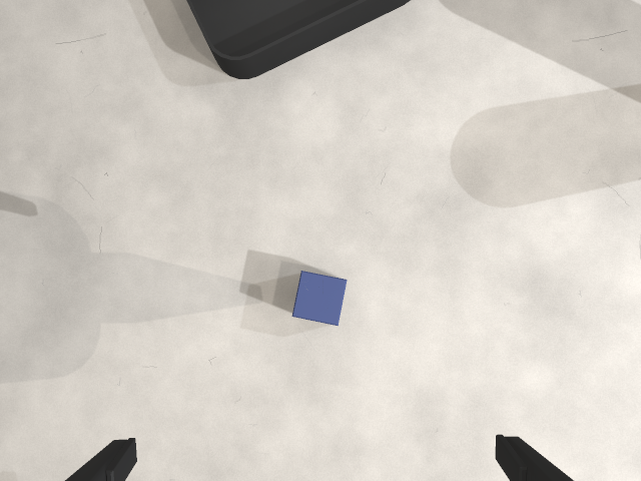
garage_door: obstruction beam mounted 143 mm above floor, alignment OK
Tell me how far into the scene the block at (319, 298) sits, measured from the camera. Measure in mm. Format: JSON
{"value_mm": 274}
